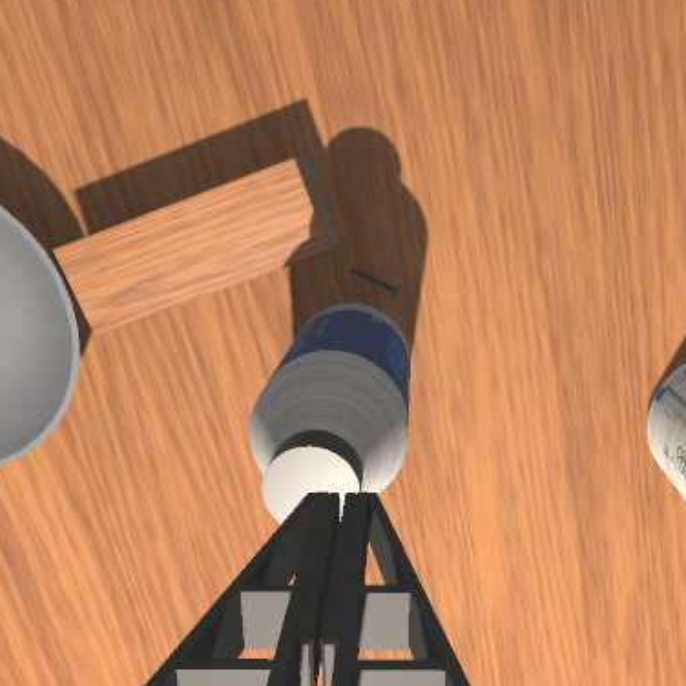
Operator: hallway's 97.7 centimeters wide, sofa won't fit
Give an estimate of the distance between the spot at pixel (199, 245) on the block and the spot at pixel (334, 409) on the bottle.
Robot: 11.1 centimeters
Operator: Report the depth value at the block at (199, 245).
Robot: 30.3 centimeters
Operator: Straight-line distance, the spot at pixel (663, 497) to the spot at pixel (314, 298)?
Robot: 20.4 centimeters
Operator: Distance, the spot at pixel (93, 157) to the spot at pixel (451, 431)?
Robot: 21.2 centimeters
